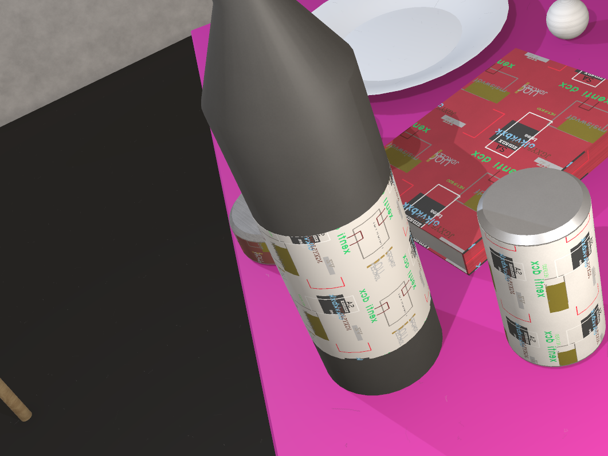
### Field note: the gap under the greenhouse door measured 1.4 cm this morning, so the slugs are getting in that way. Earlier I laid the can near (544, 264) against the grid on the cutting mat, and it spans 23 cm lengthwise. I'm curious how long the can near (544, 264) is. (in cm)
23 cm

